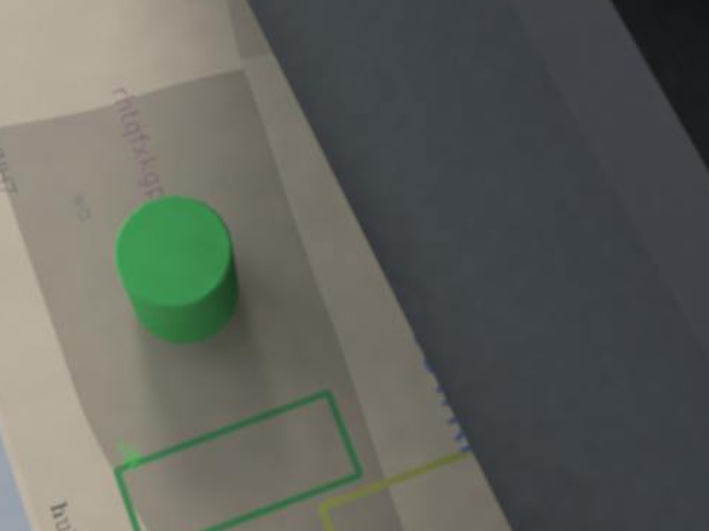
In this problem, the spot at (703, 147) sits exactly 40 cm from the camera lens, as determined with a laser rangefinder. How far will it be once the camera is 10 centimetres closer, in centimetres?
30 centimetres
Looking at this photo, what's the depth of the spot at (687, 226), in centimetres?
20 centimetres
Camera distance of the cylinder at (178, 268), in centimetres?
35.4 centimetres
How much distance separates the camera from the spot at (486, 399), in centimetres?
33.6 centimetres
